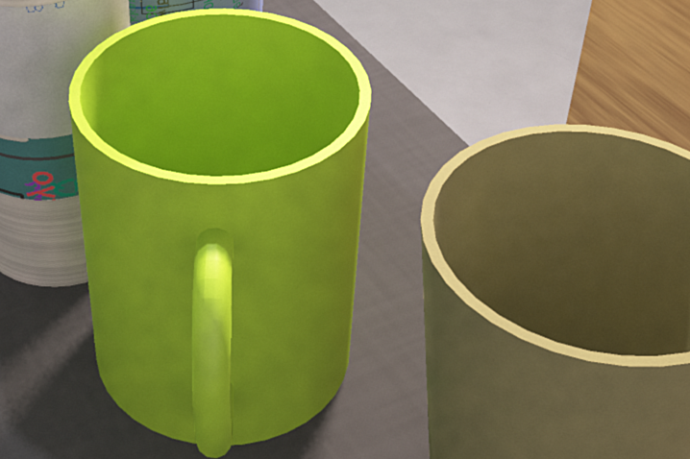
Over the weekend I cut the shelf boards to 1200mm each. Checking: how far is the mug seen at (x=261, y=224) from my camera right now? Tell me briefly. Somewhere near 334mm.
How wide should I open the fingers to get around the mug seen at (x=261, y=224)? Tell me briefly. I'd put it at 81mm.
